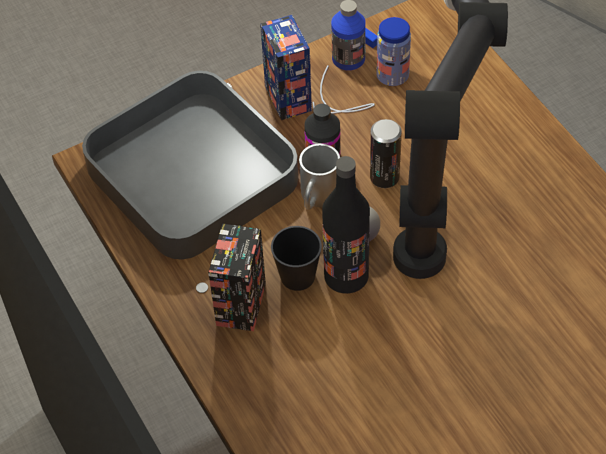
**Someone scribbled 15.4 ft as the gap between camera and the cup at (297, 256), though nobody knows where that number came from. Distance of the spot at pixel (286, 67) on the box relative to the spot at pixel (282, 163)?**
About 0.6 ft apart.

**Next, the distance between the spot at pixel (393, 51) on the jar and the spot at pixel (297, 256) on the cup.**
Somewhere around 1.5 ft.

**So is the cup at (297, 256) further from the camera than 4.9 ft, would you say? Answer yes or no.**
Yes

